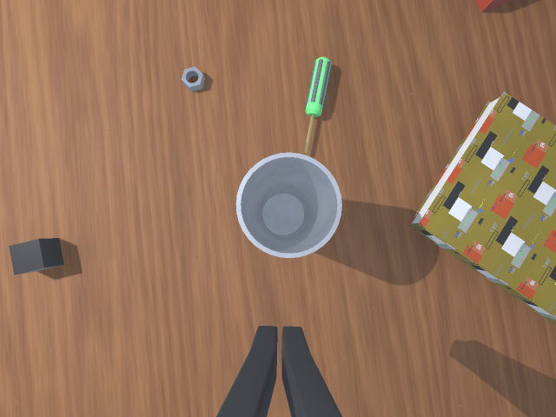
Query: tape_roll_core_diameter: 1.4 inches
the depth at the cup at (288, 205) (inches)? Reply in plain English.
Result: Close to 12 inches.
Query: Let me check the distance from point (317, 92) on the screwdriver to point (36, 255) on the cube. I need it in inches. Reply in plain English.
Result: About 12 inches, straight-line.
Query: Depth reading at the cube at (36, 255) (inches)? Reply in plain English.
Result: It's about 11 inches away.
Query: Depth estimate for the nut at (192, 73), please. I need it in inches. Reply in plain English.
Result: I'd estimate 12 inches.
